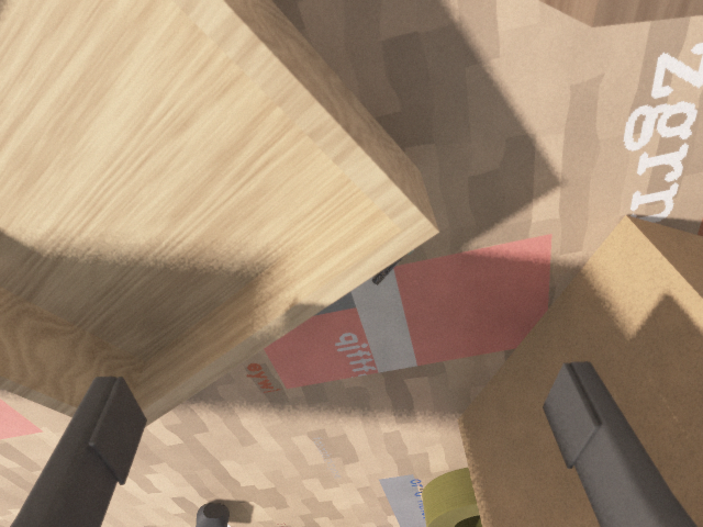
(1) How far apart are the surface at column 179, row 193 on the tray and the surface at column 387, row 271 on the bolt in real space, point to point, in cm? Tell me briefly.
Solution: Just about 6.8 cm.
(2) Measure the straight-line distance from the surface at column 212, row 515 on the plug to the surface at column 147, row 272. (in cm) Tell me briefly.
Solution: Estimated: 17.5 cm.
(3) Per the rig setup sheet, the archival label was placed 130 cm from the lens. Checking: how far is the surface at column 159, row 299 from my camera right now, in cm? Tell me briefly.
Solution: 15.2 cm.
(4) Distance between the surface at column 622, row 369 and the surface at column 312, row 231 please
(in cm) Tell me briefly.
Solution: Somewhere around 9.9 cm.
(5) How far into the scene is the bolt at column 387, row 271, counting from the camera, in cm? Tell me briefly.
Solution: Looks like 14.7 cm.
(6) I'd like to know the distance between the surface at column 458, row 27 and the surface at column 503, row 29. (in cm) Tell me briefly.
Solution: Around 1.1 cm, point to point.
